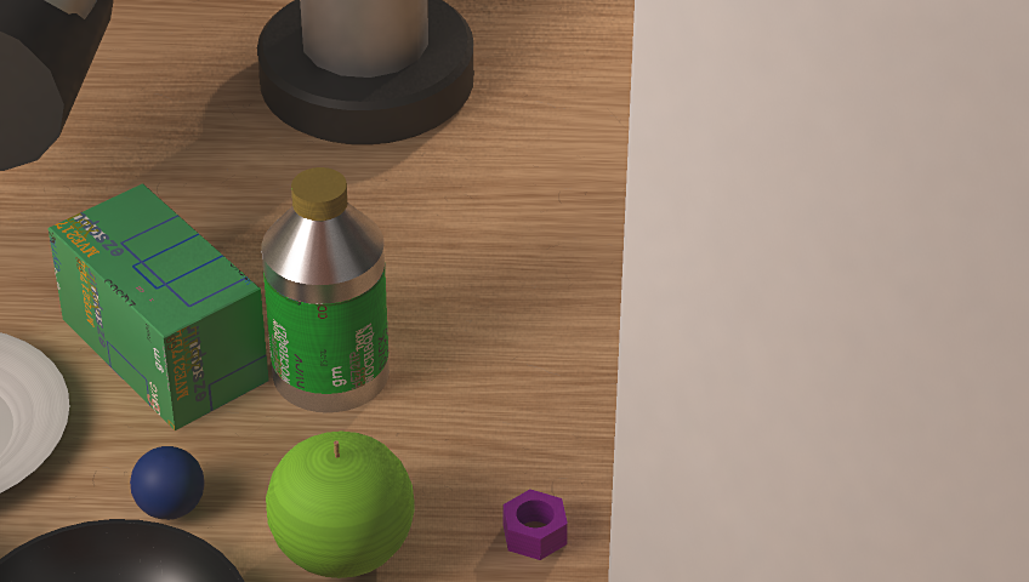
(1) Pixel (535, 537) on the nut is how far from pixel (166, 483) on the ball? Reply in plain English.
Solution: The segment joining pixel (166, 483) on the ball and pixel (535, 537) on the nut has a length of 0.7 feet.
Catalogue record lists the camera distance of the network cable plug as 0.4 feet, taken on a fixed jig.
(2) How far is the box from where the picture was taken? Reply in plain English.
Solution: The distance from the camera to the box is 4.3 feet.
